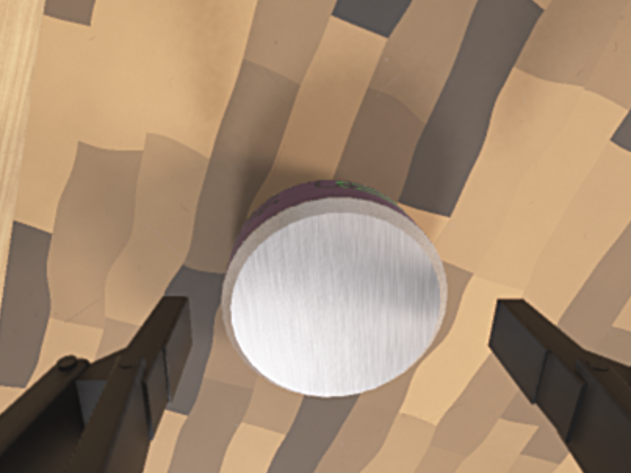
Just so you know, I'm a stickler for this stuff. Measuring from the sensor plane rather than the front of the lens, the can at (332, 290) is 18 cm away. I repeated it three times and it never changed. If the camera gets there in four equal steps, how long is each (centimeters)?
4.5
